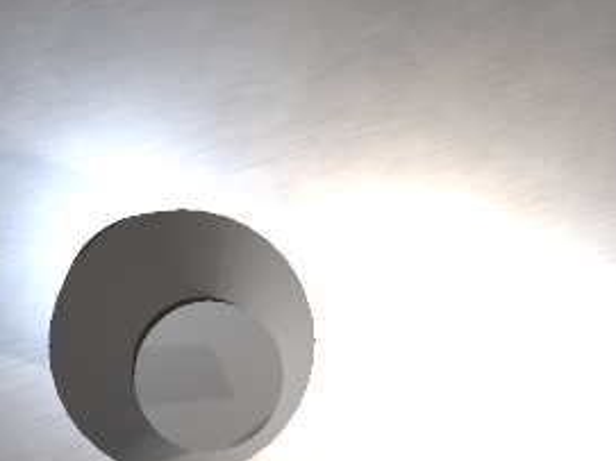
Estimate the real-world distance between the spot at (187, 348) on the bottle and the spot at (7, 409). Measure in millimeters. 200 mm.
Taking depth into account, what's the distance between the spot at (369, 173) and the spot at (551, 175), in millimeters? 73 mm.
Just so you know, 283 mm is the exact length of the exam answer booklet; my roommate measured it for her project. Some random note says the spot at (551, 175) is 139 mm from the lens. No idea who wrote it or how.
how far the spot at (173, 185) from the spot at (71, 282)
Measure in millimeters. 143 mm.
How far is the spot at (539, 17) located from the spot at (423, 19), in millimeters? 47 mm.
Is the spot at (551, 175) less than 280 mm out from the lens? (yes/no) No.
